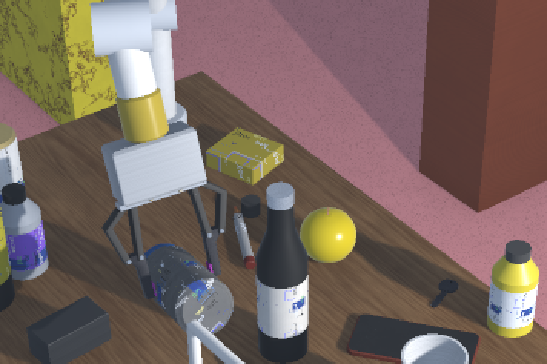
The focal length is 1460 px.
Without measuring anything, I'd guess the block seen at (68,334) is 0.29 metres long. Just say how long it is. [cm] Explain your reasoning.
Distance ≈ 174.2 cm
Edges: (33, 352), (106, 313)
Apparent span = √((106 − 33)² + (352 − 313)²) = 83 px
Real span = distance × apparent span ÷ focal length = 174.2 × 83 ÷ 1460 = 9.9 cm
